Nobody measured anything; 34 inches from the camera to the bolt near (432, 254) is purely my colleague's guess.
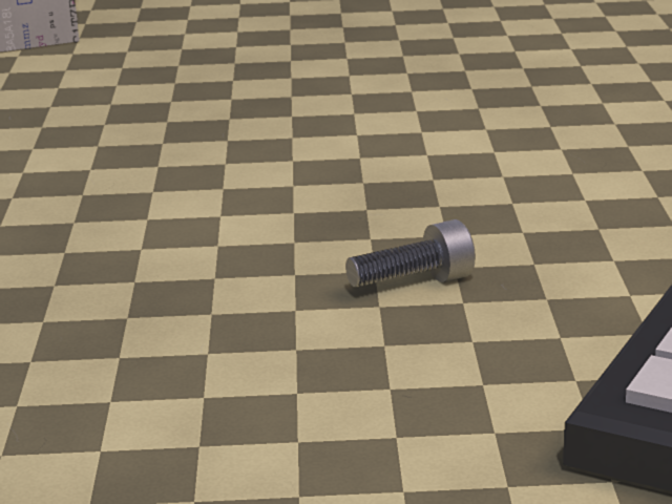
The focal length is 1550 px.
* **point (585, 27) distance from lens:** 24 inches
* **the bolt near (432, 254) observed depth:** 16 inches
